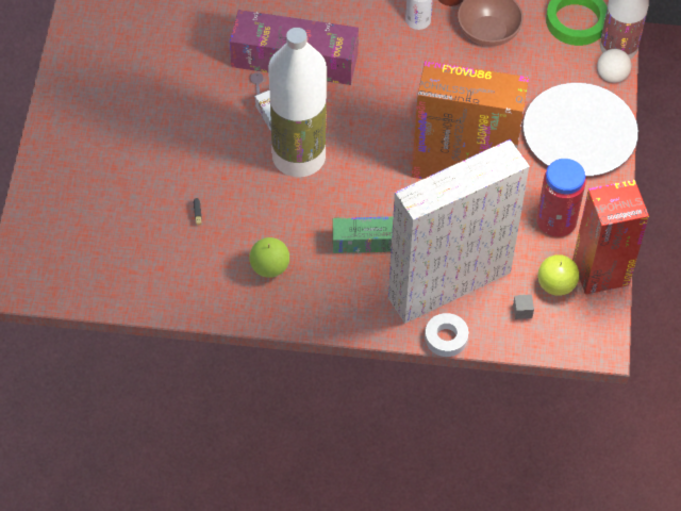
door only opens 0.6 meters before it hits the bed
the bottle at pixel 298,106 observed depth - 2.8 meters
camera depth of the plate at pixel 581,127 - 3 meters
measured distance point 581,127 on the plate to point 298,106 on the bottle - 0.5 meters
